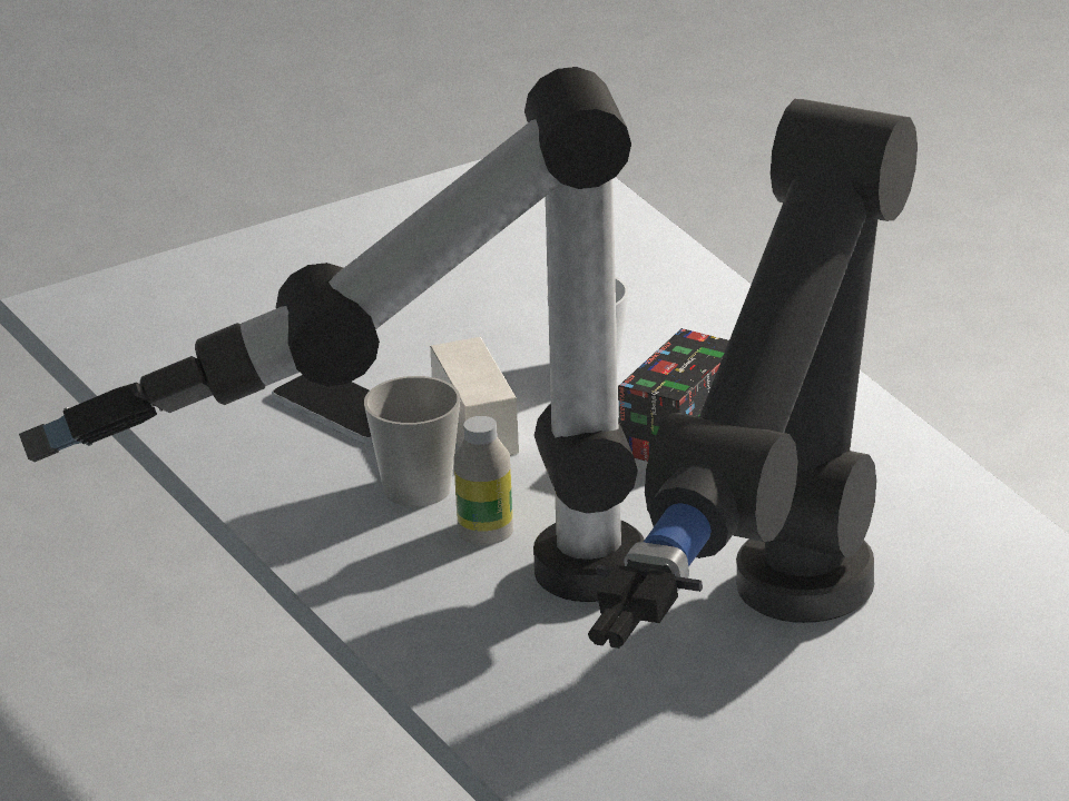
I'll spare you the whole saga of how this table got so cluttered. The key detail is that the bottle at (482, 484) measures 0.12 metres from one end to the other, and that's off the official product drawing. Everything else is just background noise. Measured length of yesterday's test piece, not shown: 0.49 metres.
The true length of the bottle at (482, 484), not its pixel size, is 0.12 metres.
